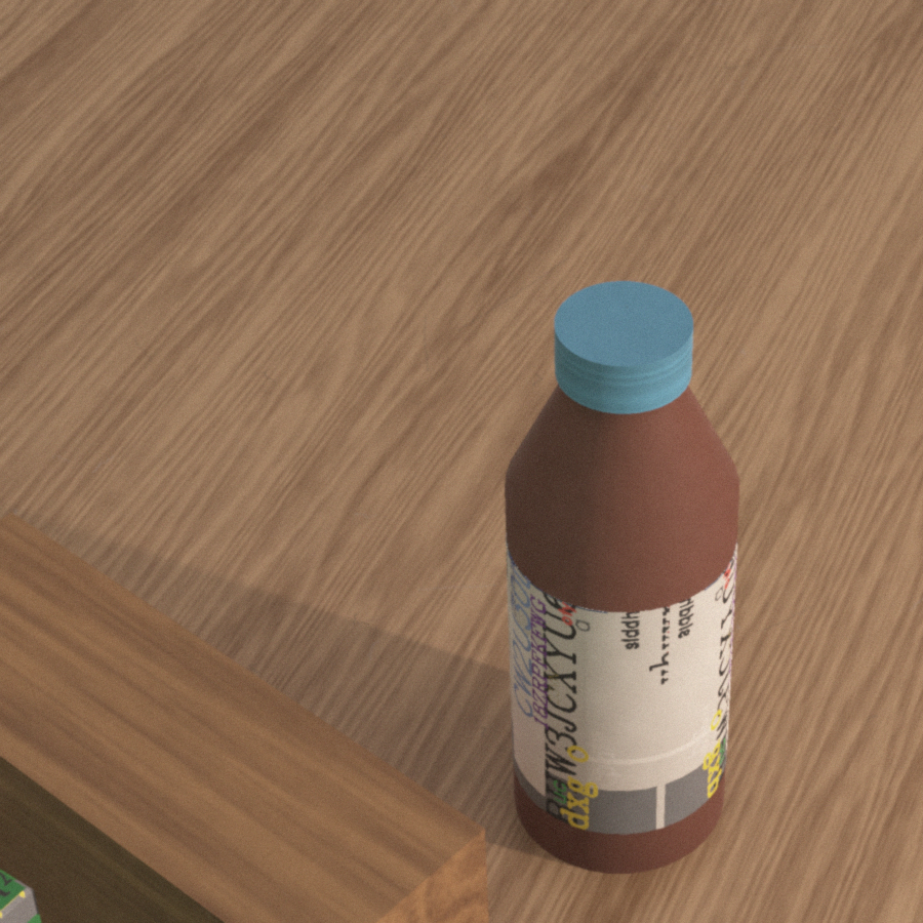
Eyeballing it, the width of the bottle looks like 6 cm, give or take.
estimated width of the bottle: 5 cm
